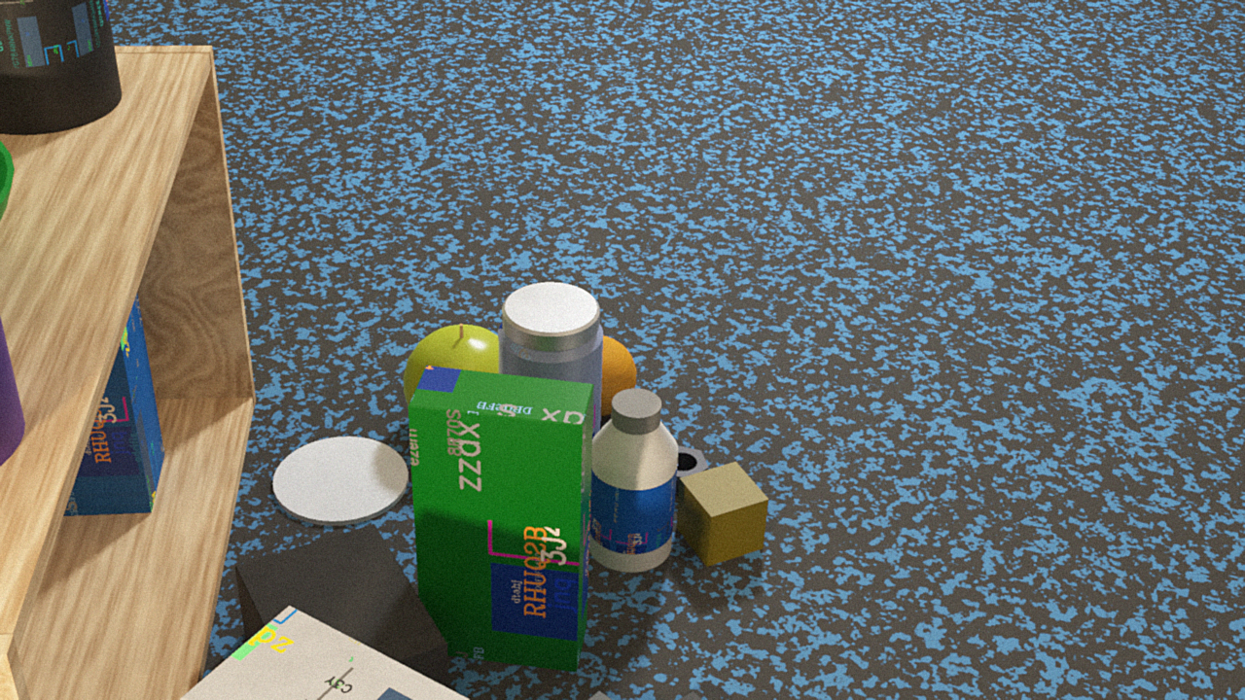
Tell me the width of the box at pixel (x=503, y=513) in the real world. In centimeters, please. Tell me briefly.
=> Approximately 9.6 centimetres.
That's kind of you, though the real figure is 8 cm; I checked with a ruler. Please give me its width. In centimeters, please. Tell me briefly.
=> It's 8 centimetres, as stated.
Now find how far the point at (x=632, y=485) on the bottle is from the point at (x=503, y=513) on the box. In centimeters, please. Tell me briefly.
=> It comes to 9.8 centimetres.
